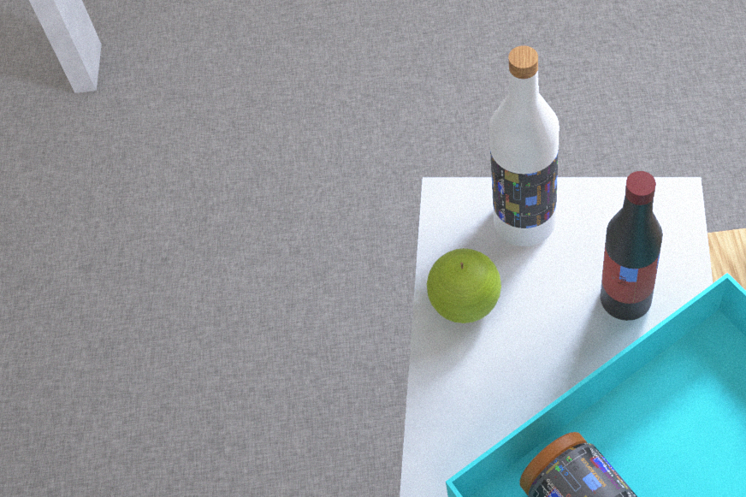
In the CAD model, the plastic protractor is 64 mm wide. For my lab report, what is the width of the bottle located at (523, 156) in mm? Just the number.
73

